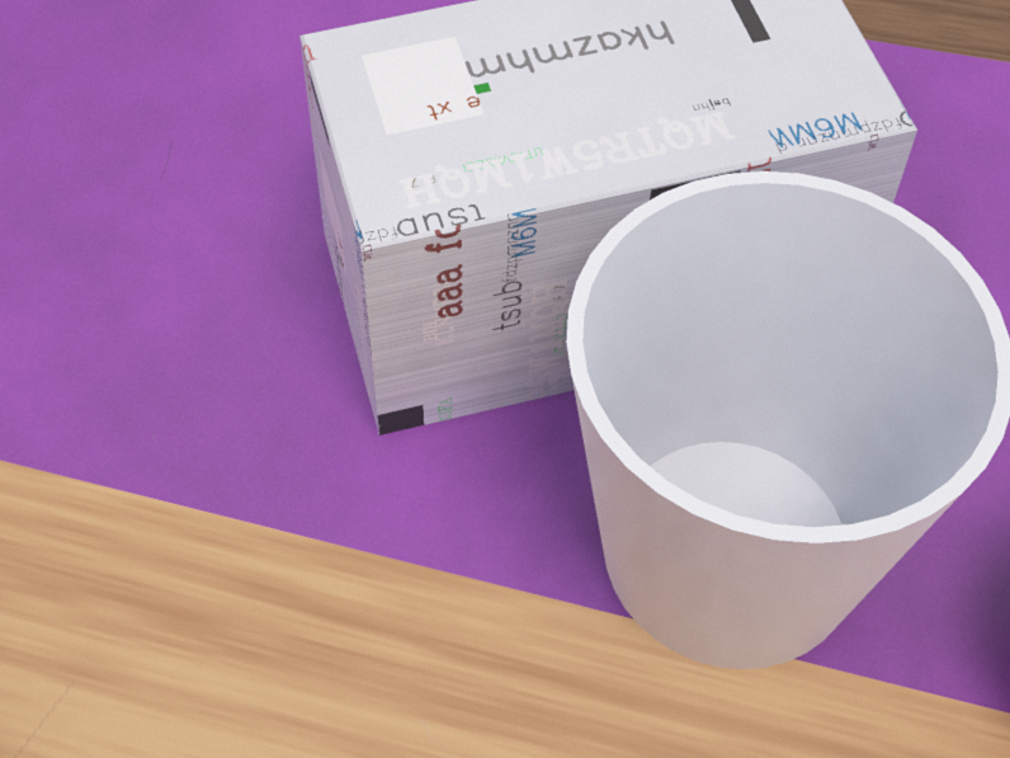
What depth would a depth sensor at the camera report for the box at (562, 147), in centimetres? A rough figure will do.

around 35 centimetres

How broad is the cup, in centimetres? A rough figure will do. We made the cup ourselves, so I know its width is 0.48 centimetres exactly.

About 8 centimetres, going by the photo. Is 0.48 centimetres a typo?

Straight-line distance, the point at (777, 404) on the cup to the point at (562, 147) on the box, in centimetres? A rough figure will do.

around 8 centimetres

